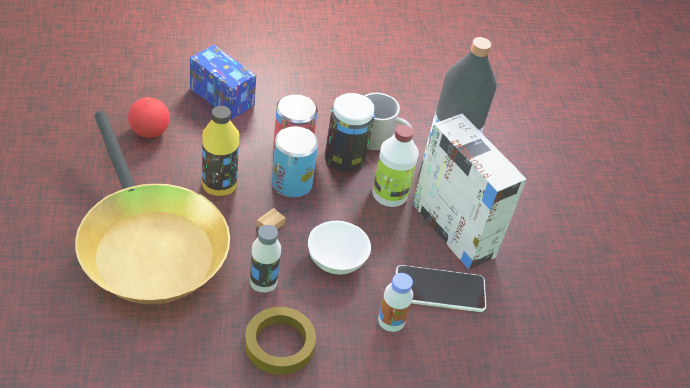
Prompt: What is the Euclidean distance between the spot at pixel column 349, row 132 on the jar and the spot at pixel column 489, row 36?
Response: About 58 centimeters.

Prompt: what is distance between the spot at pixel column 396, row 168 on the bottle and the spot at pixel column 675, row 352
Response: About 55 centimeters.

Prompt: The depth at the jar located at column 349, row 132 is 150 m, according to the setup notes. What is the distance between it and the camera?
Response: 150 m can't be right. It looks like about 153 centimeters.

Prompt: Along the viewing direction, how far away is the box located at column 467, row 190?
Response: About 141 centimeters.

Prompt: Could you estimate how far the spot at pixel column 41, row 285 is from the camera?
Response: About 136 centimeters.

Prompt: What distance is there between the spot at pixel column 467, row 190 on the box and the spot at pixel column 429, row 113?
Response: About 37 centimeters.

